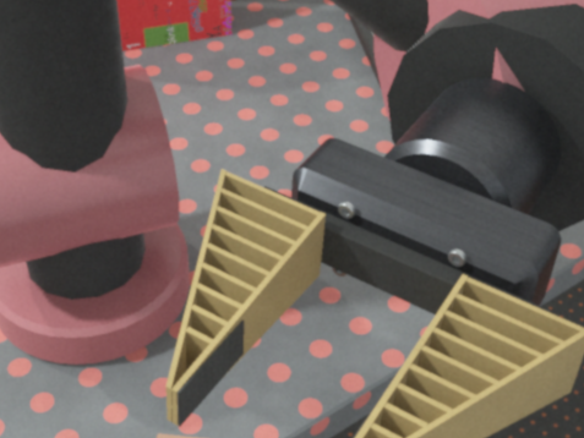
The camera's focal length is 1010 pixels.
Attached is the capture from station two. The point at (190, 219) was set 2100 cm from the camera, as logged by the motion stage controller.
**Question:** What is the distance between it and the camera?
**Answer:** Roughly 77.1 cm. The 2100 cm figure must have the wrong number or unit.

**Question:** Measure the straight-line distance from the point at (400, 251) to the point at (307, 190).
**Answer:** About 3.3 cm, straight-line.

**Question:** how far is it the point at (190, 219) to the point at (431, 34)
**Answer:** Around 46.4 cm, point to point.

